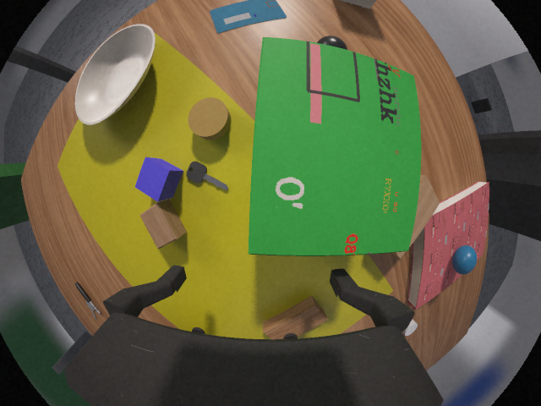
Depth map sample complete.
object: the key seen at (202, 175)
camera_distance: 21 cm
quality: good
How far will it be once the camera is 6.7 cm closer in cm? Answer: 14.3 cm
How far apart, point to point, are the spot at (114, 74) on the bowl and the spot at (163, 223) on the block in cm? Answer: 27.2 cm
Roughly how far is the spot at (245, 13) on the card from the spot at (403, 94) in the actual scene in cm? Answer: 26.1 cm
